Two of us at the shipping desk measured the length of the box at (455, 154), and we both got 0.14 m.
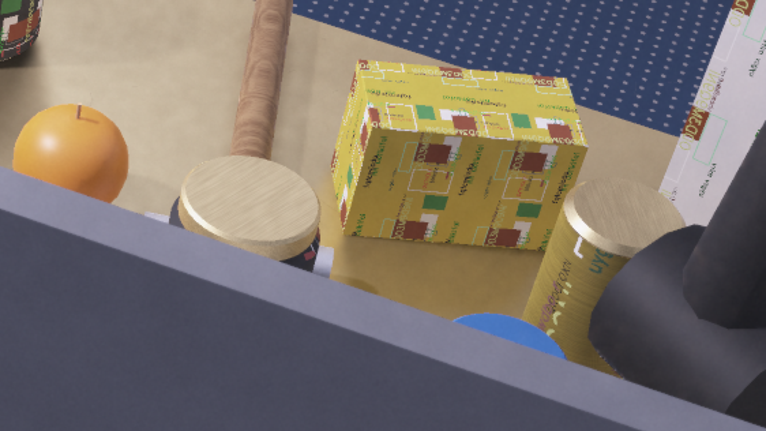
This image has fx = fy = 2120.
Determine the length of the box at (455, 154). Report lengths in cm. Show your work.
Real span = 14.0 cm (from the question)
Answer: 14.0 cm
